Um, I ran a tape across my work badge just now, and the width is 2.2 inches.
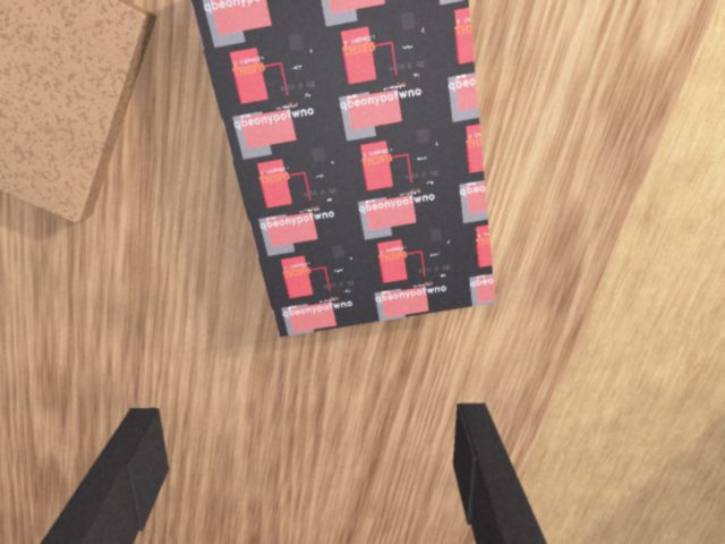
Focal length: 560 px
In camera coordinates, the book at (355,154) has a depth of 14 inches.
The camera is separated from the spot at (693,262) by 46.4 inches.
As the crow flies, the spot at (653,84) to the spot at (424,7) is 6.7 inches.
